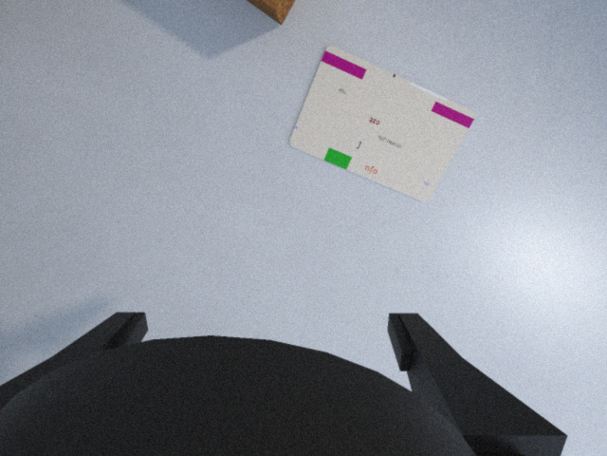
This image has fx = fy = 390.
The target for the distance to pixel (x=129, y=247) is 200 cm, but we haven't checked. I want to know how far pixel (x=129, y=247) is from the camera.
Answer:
23.4 cm
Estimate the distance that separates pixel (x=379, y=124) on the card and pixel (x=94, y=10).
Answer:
15.3 cm
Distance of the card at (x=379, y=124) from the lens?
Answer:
20.6 cm
